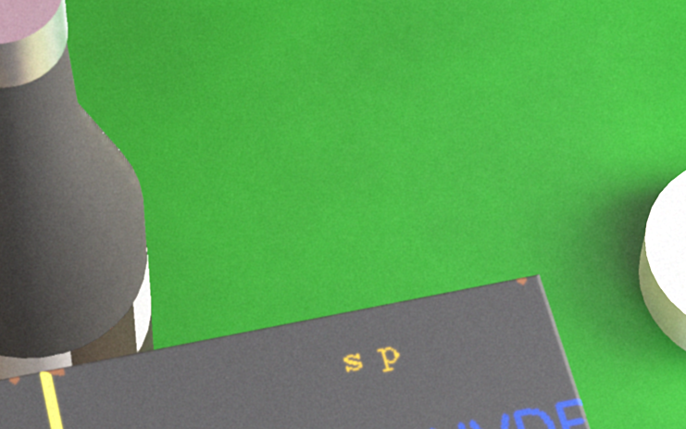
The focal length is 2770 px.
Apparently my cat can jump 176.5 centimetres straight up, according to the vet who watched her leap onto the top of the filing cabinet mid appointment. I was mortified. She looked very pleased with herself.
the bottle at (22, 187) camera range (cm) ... 66.7
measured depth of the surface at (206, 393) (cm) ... 51.3
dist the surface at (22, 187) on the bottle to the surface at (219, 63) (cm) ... 24.4
